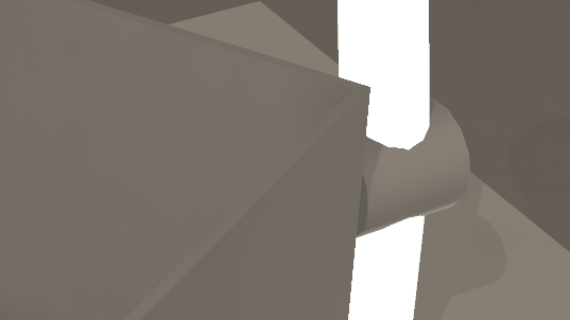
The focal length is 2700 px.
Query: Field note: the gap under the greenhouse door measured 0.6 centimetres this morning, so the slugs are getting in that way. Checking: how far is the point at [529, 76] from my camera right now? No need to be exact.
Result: Depth: 336 centimetres.
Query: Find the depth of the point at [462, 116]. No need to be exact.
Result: Estimated at 327 centimetres.
